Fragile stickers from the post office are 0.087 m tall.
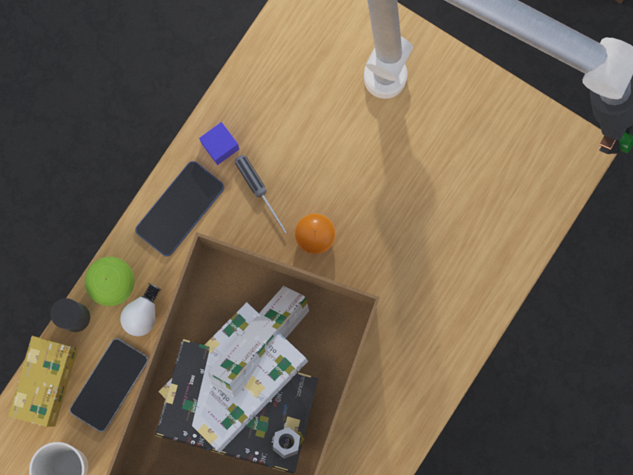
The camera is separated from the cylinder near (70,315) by 2.1 m.
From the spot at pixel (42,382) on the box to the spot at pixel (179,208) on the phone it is 0.4 m.
